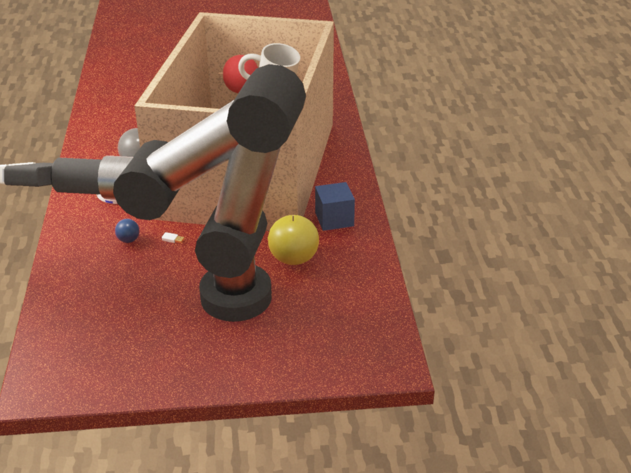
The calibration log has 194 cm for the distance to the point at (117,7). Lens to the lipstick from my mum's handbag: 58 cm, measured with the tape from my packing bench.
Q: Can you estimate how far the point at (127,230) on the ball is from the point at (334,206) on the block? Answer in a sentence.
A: The direct distance between the point at (334,206) on the block and the point at (127,230) on the ball works out to 29 cm.
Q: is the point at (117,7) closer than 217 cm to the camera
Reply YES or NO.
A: YES
